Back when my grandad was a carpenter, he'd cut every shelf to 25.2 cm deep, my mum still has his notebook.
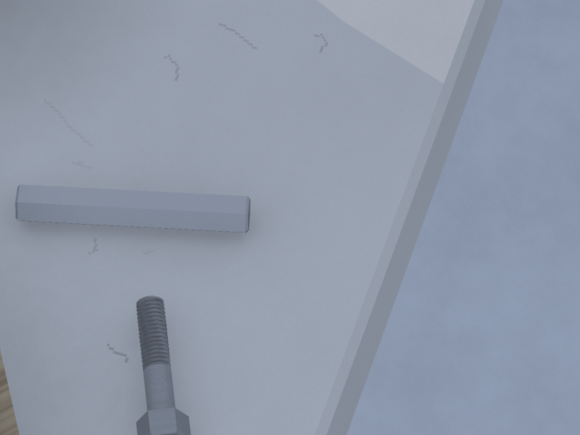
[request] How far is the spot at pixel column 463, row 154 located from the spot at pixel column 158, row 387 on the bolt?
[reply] ~114.6 cm.
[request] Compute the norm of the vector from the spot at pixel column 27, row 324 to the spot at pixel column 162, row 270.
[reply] ~3.1 cm.
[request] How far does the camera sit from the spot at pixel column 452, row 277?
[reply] ~163.9 cm.
